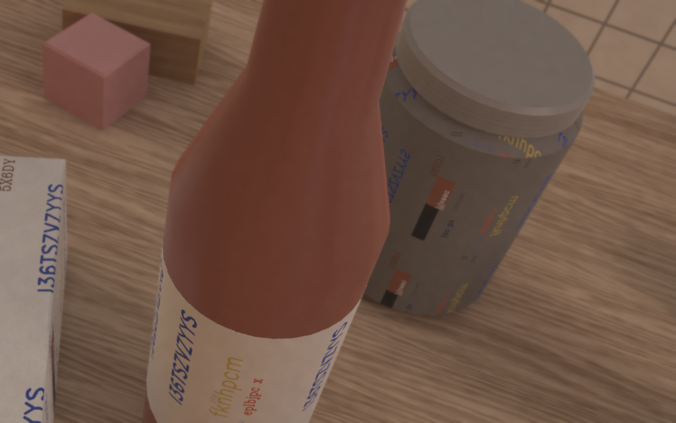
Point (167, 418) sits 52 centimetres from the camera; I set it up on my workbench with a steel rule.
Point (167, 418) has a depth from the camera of 52 centimetres.
